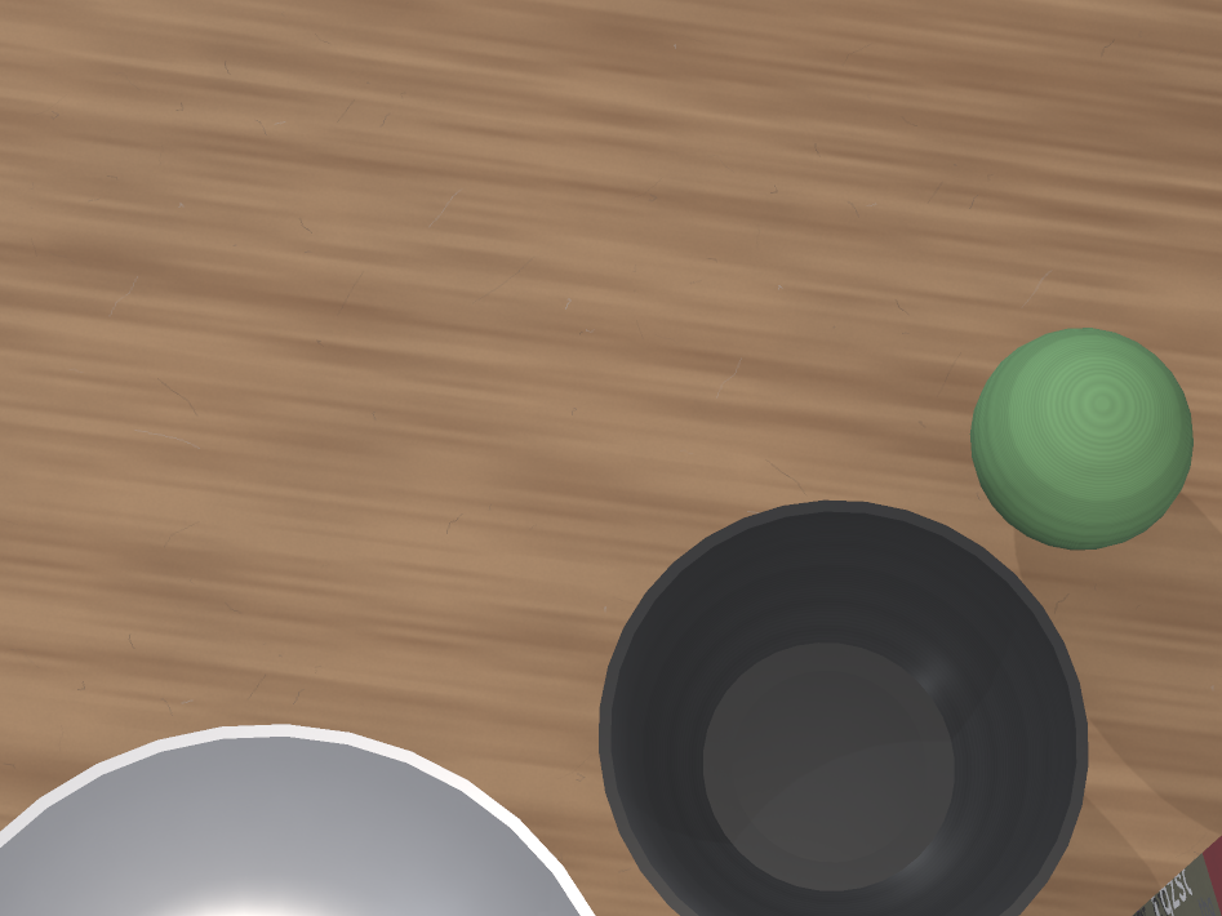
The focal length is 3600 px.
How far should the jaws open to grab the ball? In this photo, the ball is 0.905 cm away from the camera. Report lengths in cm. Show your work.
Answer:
0.905 cm can't be right, so I'll go by the picture.
Depth ≈ 90.5 cm
Edges: (975, 465), (1190, 411)
Size in the image = √((1190 − 975)² + (465 − 411)²) = 222 px
Physical size = depth × size in the image / focal length = 90.5 × 222 / 3600 = 5.6 cm
